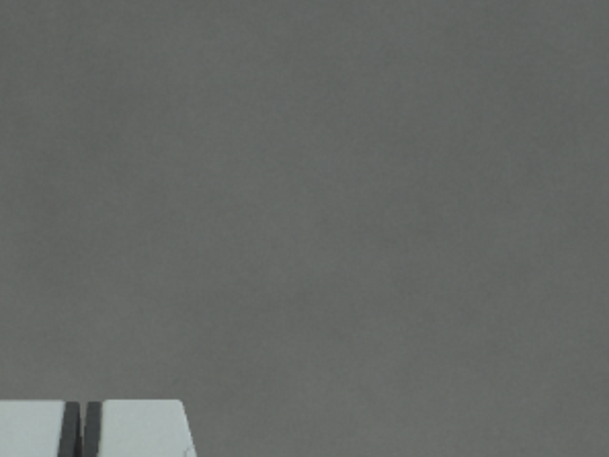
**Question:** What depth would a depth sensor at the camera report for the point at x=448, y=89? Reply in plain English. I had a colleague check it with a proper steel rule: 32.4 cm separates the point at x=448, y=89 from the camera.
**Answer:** Depth: 32.4 cm.

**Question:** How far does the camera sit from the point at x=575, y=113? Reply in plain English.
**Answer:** The depth is 33.4 cm.

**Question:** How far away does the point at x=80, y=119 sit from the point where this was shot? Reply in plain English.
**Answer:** 31.1 cm.

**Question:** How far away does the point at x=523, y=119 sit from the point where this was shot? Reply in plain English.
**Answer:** That's 33.3 cm.

